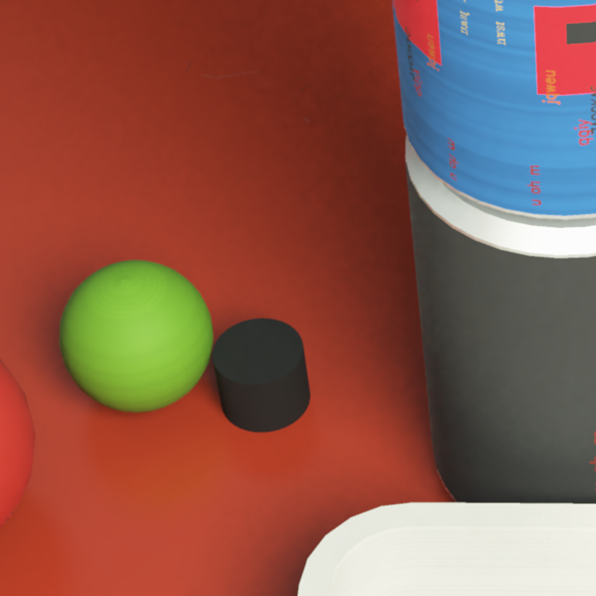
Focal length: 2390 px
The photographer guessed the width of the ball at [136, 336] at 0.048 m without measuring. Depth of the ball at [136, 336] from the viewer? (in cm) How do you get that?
Physical size ≈ 3.9 cm
Edge pixels: (60, 336), (213, 336)
Apparent size = 213 - 60 = 153 px
Depth = focal length × physical size / apparent size = 2390 × 3.9 / 153 = 60.9 cm
